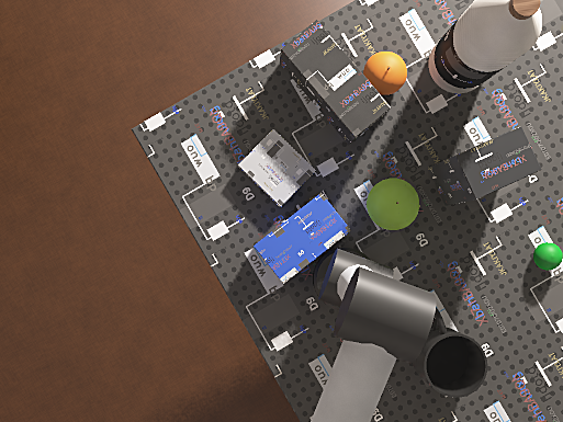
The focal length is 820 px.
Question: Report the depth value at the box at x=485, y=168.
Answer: I'd estimate 40.8 inches.

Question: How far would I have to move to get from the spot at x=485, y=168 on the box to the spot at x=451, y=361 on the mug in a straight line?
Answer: Just about 12.4 inches.

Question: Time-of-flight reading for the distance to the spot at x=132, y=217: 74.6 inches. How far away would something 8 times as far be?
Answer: That comes to 596.8 inches.

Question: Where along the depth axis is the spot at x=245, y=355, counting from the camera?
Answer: 74.4 inches from the camera.

